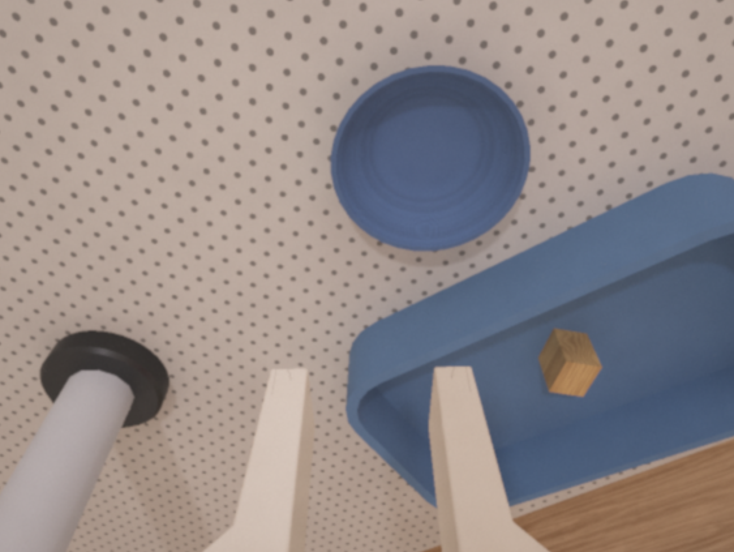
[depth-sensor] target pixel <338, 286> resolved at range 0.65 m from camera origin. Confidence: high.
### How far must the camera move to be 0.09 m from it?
0.56 m

